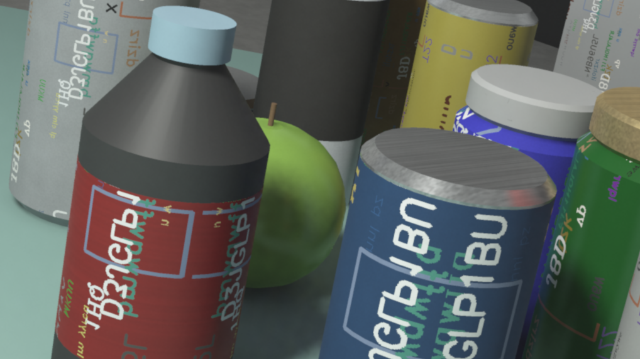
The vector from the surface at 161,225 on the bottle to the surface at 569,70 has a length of 268 millimetres.
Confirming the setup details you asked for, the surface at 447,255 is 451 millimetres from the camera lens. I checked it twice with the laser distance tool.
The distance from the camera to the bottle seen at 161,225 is 497 millimetres.
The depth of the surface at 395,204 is 453 millimetres.
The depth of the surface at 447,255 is 451 millimetres.
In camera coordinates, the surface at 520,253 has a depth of 459 millimetres.
